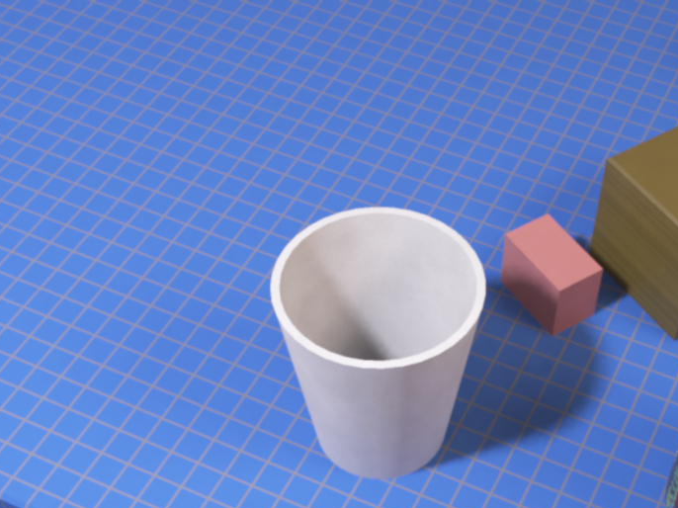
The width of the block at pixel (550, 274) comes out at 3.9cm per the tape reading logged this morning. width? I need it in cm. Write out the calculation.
Physical span ≈ 3.9 cm, as given
There's nothing to calculate: the width is 3.9 cm.
